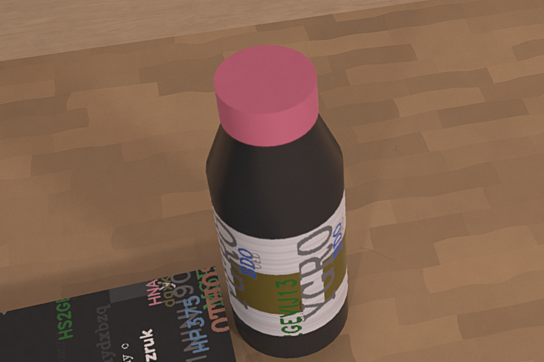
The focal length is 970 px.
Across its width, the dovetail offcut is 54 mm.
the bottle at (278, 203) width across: 42 mm
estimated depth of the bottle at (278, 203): 293 mm
